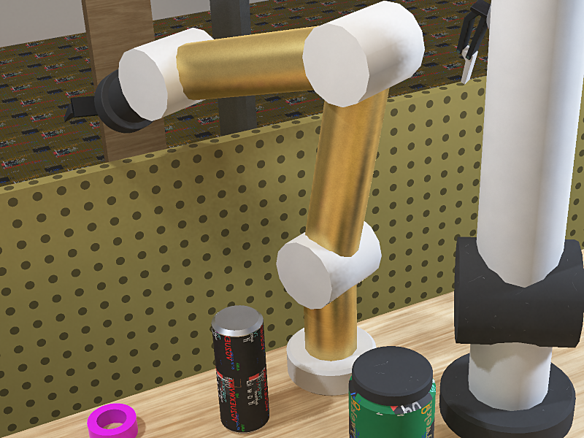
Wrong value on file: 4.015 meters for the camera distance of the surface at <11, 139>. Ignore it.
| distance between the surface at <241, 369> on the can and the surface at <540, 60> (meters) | 0.424 |
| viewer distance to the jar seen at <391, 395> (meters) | 0.881 |
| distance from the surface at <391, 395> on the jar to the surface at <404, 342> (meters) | 0.281 |
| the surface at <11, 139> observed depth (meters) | 3.999 |
